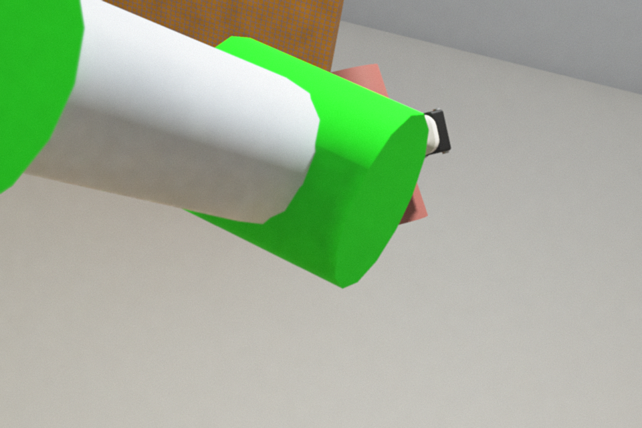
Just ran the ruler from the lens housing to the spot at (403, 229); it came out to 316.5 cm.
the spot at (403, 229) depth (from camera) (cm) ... 316.5
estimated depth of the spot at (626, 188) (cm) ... 348.8
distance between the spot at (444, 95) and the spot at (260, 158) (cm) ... 320.6
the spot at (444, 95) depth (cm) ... 374.2
